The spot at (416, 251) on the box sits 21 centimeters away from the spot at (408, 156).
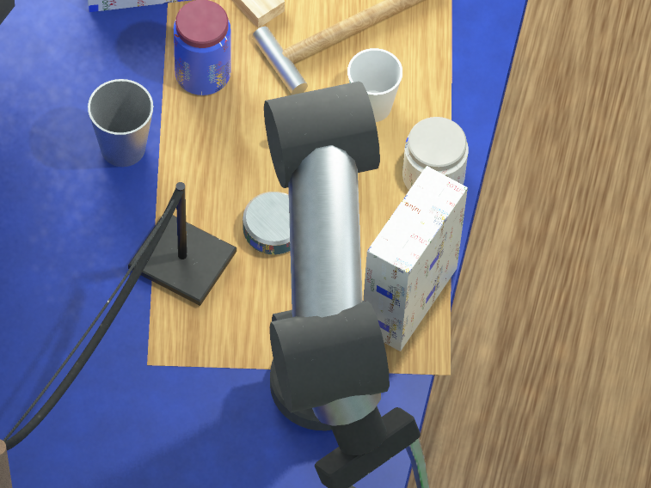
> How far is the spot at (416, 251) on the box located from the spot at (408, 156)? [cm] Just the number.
21
